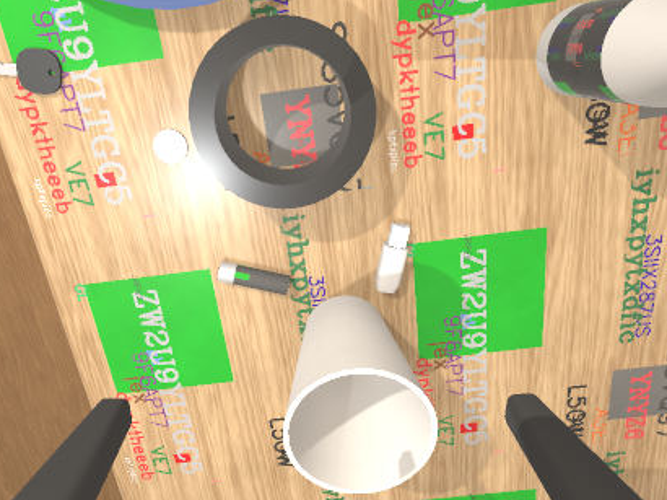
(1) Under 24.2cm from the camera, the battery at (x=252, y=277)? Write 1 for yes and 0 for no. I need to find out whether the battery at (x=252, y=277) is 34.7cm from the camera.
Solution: 0
